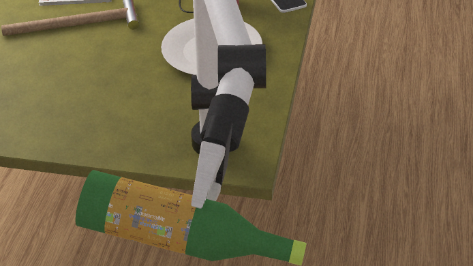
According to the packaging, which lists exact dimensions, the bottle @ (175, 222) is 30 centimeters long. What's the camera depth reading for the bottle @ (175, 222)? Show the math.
Physical size ~ 30.0 cm (as stated)
Edges: (80, 196), (303, 254)
Size in pixels = sqrt((303 - 80)**2 + (254 - 196)**2) = 230 px
Focal length ~ 870 px
Distance from the camera = focal length * physical size / size in pixels = 870 * 30.0 / 230 = 113.5 cm
